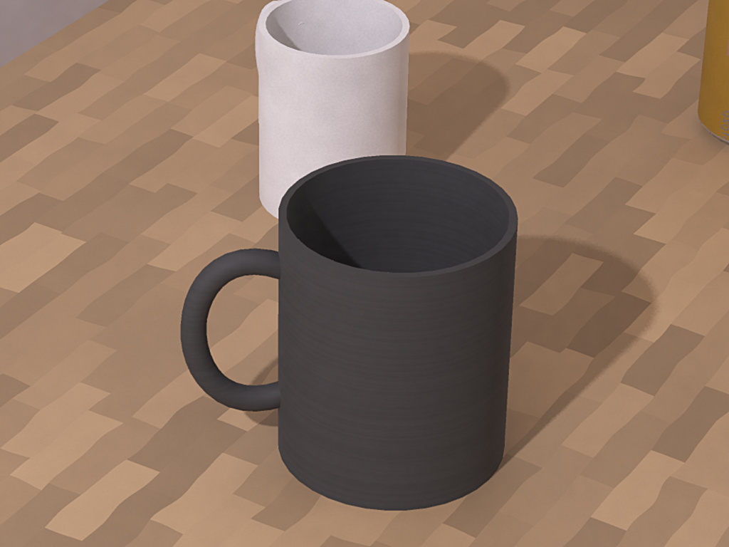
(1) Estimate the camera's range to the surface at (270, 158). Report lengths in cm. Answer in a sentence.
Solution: The surface at (270, 158) sits about 110.6 centimetres away.
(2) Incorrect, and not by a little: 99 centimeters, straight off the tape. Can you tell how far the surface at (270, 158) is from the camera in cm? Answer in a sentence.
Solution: The answer is 99 centimetres.
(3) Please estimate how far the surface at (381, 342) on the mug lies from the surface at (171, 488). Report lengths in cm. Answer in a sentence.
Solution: It comes to 9.7 centimetres.
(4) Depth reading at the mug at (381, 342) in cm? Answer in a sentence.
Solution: It's 80.4 centimetres away.
